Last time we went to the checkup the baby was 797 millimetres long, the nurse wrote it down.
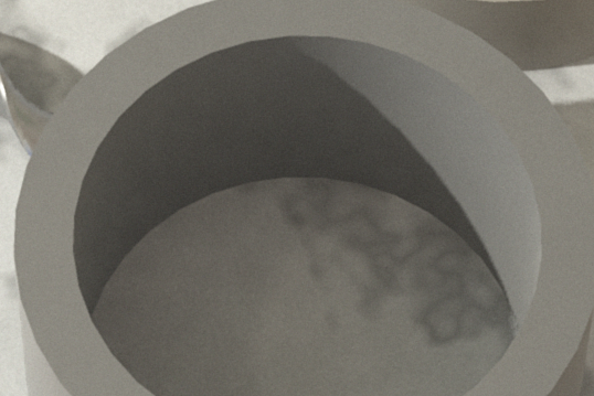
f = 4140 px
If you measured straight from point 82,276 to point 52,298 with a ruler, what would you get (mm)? 31 millimetres.
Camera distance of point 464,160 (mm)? 704 millimetres.
